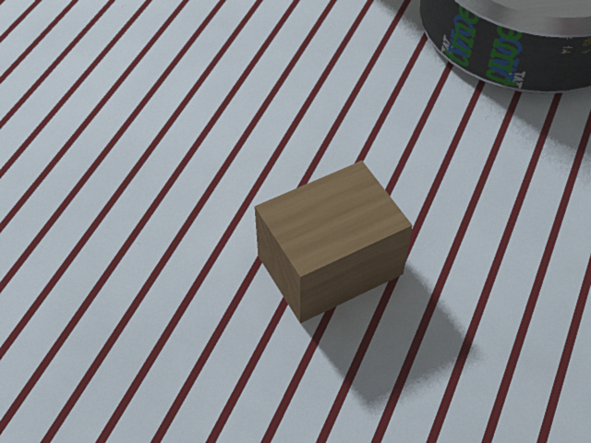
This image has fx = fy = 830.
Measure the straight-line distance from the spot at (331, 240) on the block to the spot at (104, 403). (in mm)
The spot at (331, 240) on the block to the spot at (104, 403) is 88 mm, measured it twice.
88 mm
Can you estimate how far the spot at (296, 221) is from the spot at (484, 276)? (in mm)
71 mm
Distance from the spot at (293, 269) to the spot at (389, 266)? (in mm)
38 mm
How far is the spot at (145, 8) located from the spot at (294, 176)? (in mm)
119 mm
